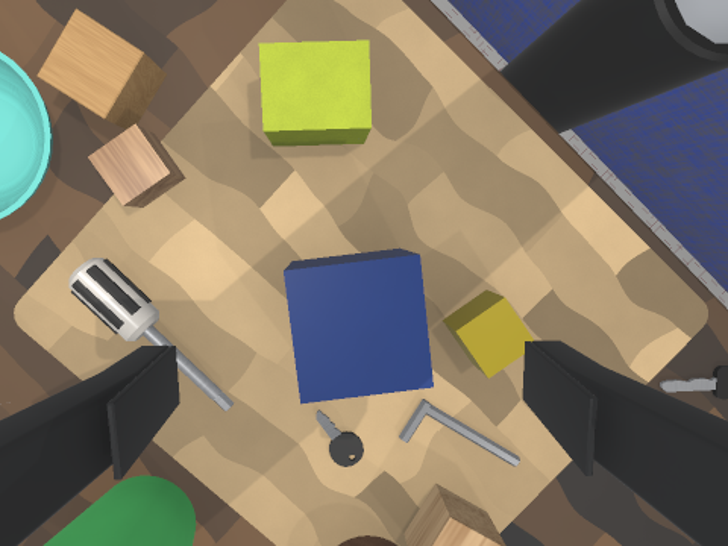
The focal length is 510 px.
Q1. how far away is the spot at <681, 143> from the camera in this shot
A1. 83.7 cm

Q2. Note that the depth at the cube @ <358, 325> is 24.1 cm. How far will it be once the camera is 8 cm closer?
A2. 16.1 cm

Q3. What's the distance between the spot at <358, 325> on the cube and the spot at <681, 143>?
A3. 81.4 cm

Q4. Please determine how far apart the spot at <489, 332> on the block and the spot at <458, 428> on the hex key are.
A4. 6.9 cm

